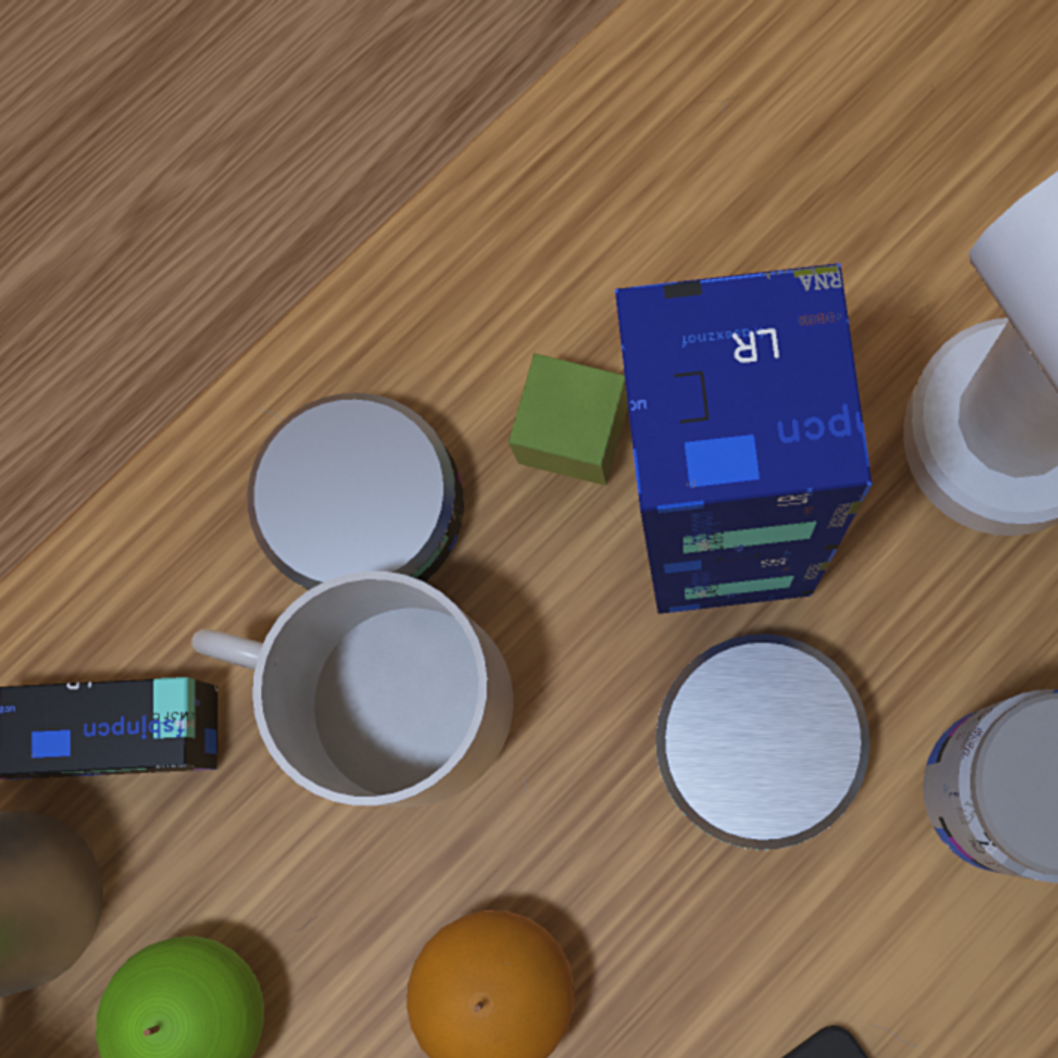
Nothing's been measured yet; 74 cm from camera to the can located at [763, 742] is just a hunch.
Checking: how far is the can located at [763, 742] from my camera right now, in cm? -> ~61 cm
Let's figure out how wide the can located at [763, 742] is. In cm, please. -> ~8 cm
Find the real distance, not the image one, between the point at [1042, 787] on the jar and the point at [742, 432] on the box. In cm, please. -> ~18 cm
